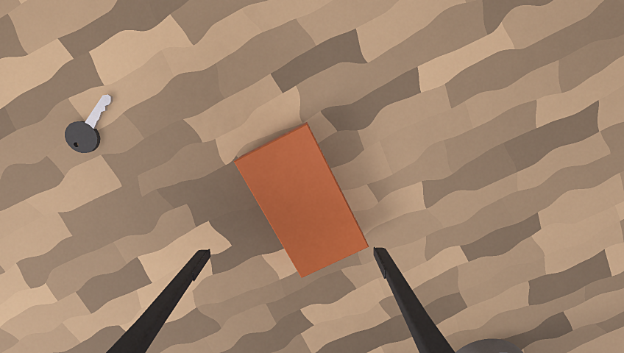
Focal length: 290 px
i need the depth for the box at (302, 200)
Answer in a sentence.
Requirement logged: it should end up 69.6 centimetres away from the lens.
I'd estimate 22.5 centimetres.
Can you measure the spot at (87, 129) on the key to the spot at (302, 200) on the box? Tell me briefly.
Close to 17.9 centimetres.
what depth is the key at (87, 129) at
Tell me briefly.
Around 23.1 centimetres.
